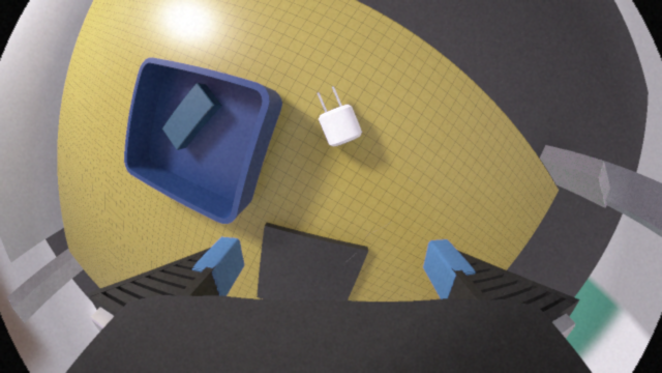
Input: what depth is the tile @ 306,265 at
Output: 22.1 cm
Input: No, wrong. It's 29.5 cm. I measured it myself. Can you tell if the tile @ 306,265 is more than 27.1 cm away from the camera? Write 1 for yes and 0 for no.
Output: 1
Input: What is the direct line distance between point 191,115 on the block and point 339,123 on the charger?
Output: 17.9 cm
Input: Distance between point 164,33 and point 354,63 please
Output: 29.1 cm
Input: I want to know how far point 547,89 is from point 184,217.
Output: 258.7 cm
